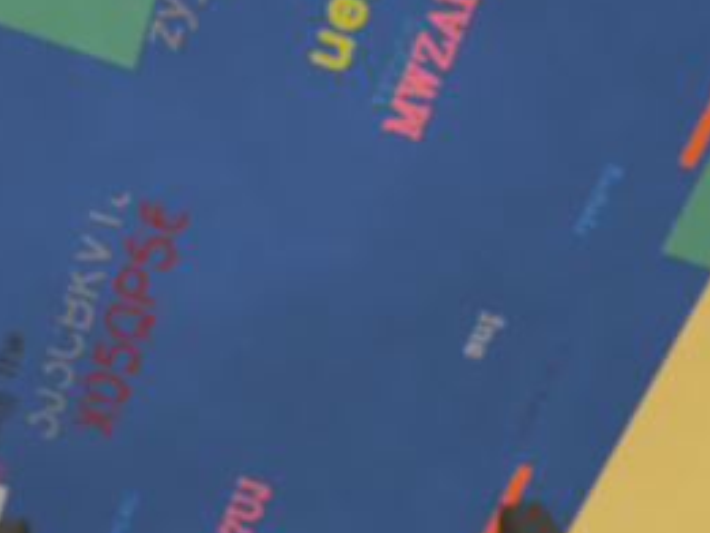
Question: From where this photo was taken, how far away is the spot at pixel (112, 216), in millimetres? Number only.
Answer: 217

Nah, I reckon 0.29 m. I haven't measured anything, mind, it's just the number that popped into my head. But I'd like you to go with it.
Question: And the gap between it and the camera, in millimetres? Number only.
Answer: 217

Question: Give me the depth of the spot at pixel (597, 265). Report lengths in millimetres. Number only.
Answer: 230

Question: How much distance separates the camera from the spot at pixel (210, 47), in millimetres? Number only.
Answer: 206

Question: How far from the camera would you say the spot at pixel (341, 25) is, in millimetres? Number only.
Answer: 207

